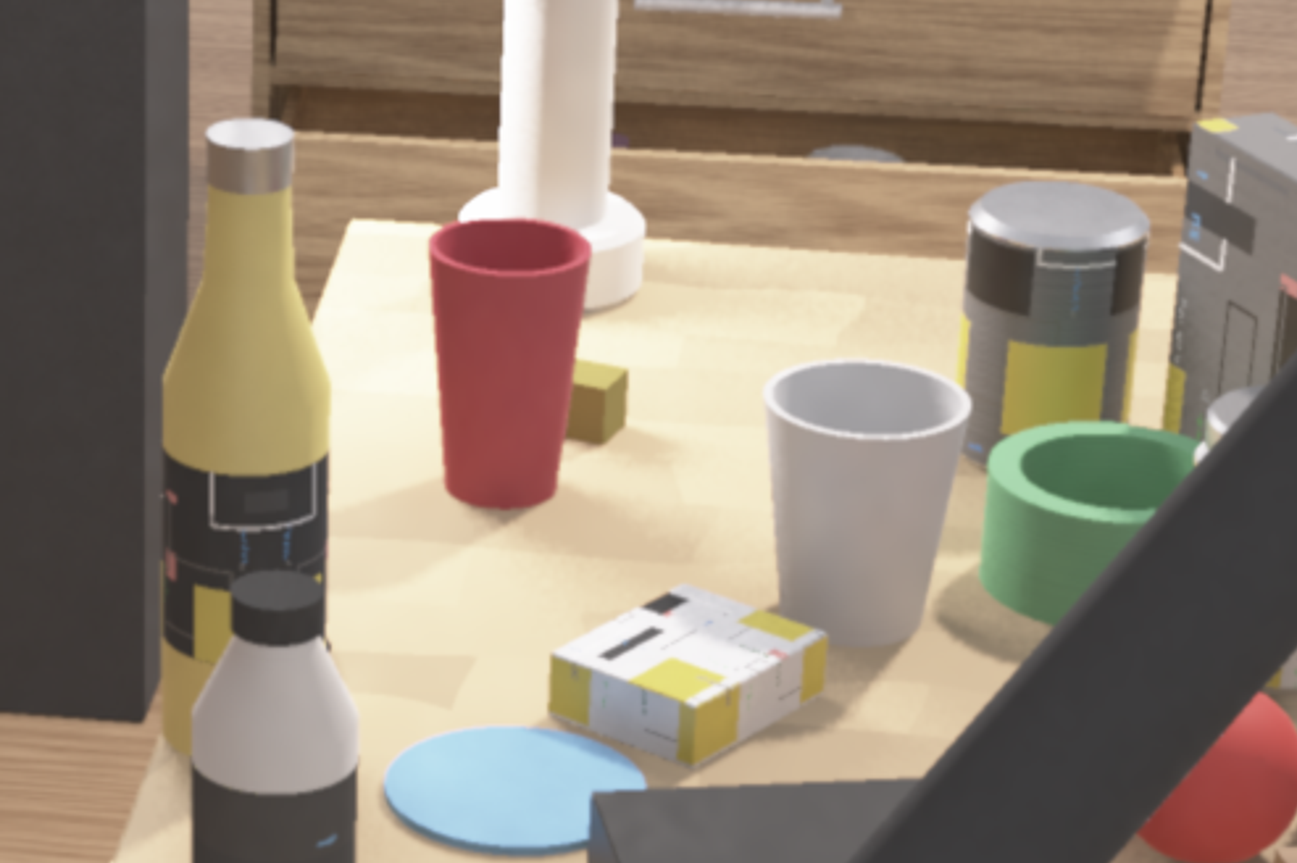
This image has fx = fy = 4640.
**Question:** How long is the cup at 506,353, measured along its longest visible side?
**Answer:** ~0.4 ft

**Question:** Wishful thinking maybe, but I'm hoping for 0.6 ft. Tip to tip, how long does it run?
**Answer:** ~0.4 ft

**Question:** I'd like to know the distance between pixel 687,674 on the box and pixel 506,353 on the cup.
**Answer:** ~0.7 ft

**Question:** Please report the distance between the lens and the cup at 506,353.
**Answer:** ~6.1 ft

